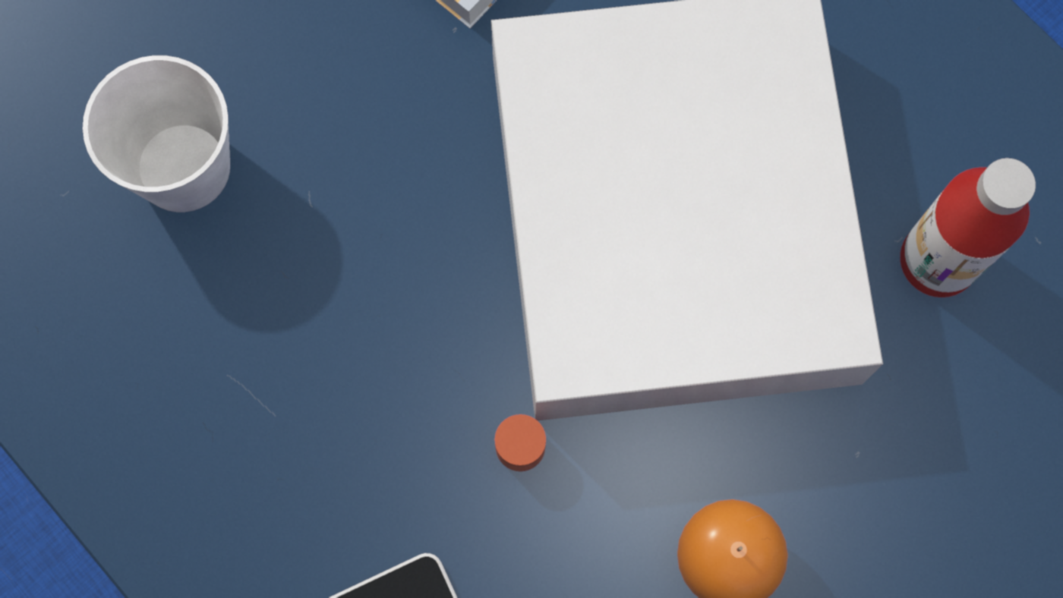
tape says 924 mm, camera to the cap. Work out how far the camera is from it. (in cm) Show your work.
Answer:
Depth ≈ 92.4 cm (given)
So the depth is 92.4 cm.
